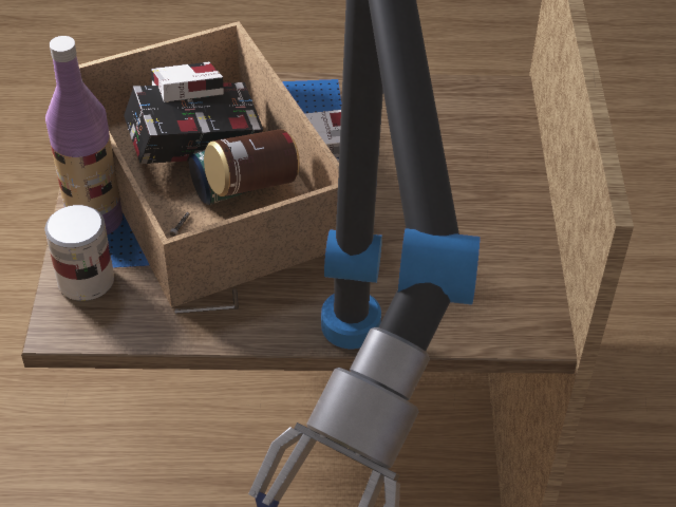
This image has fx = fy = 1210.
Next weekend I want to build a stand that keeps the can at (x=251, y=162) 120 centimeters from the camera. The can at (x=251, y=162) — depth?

158.1 centimeters

